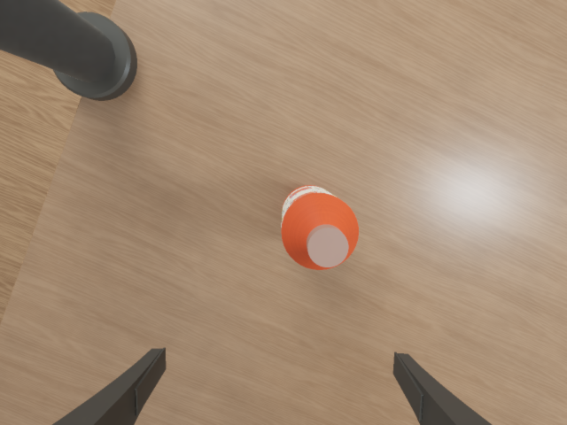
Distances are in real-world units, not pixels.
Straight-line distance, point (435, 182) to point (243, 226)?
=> Approx. 10 inches
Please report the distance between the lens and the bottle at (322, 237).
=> Approx. 9 inches
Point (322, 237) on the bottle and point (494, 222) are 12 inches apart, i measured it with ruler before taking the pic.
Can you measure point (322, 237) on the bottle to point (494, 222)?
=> 12 inches
